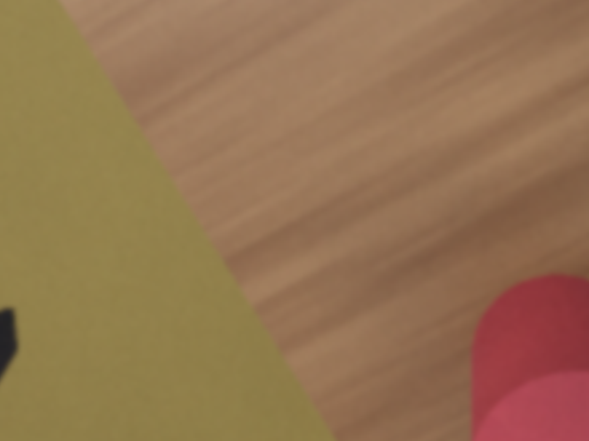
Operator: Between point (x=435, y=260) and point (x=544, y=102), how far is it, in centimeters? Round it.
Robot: 5 cm
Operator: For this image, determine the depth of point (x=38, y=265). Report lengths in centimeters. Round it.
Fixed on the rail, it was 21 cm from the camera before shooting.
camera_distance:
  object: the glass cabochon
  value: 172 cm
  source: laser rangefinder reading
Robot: 21 cm
